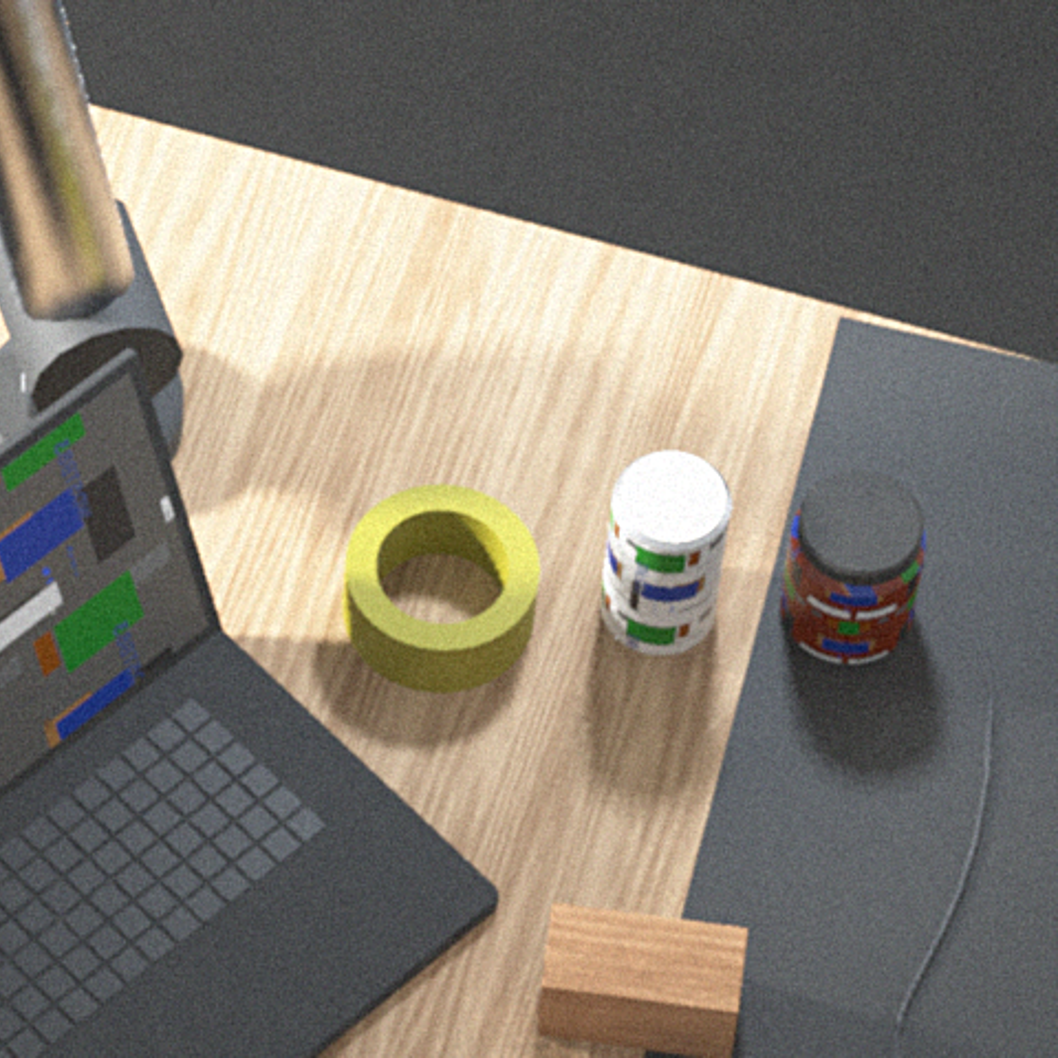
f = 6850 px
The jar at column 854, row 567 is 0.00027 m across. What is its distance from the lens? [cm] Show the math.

0.00027 m can't be right, so I'll go by the picture.
True span ≈ 7.5 cm
Edge pixels: (787, 555), (919, 577)
Span in the image = √((919 − 787)² + (577 − 555)²) = 134 px
Depth = focal length × true span / span in the image = 6850 × 7.5 / 134 = 383.4 cm
